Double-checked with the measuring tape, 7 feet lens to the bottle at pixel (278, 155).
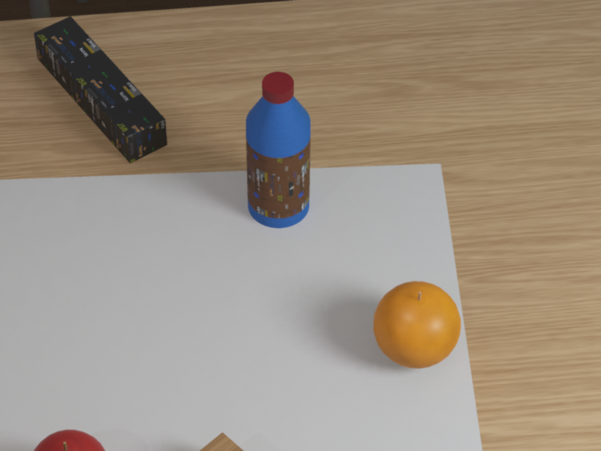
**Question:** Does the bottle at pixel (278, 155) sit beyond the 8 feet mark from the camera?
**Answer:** No.

